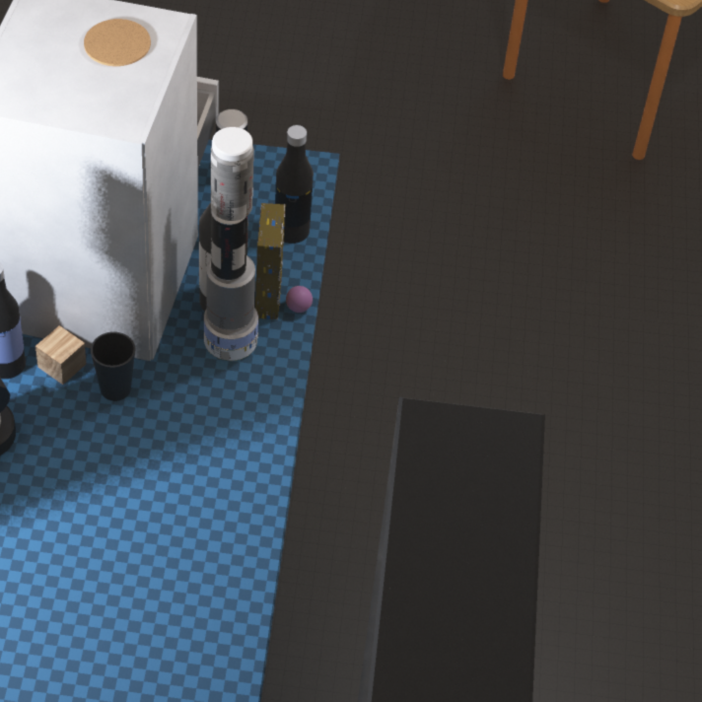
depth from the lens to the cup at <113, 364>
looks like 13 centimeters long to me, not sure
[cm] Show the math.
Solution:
Real span ~ 10.7 cm
Edges: (112, 332), (112, 400)
Span in pixels = 400 - 332 = 68 px
Focal length ~ 1840 px
Distance = focal length * real span / span in pixels = 1840 * 10.7 / 68 = 289.5 cm
